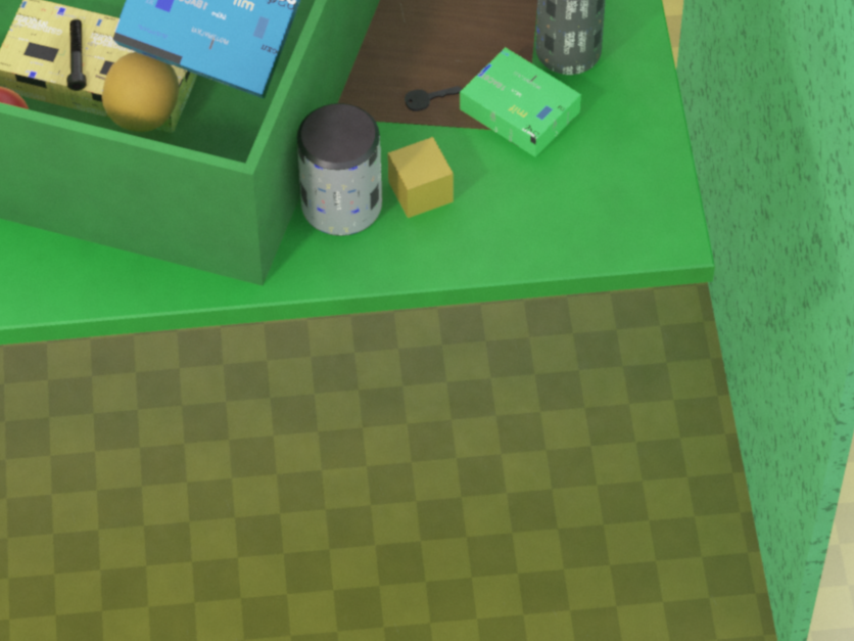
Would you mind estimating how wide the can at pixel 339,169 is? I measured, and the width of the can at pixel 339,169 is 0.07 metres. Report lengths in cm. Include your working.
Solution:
Actual span ~ 7.0 cm (given)
No estimate is needed, so the answer is 7.0 cm.
